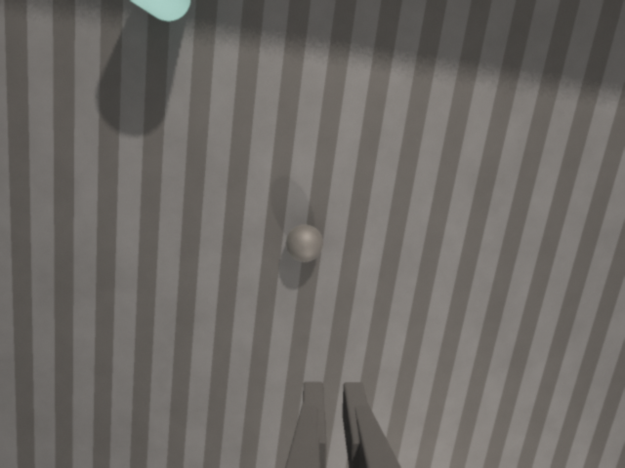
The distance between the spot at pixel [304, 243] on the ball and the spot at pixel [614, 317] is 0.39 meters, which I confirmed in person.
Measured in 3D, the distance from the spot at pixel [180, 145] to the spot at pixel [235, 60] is 0.103 meters.
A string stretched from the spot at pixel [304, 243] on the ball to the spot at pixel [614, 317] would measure 0.39 meters.
